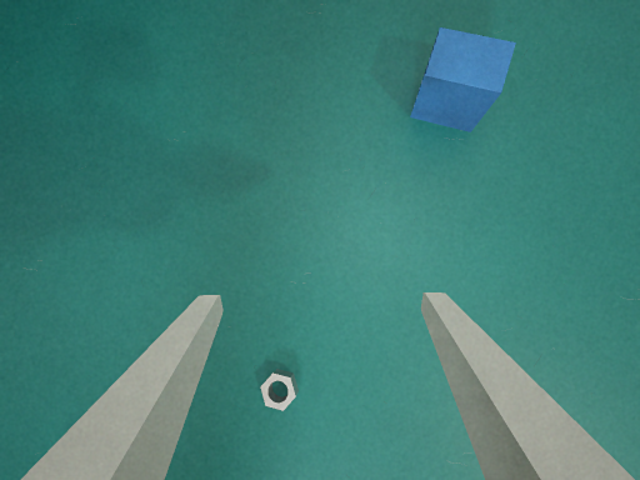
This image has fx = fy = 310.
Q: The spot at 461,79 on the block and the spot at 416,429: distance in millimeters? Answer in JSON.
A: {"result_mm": 266}
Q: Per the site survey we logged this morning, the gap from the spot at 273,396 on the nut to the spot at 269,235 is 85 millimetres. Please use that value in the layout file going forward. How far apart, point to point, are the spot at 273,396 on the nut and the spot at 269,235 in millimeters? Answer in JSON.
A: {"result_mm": 85}
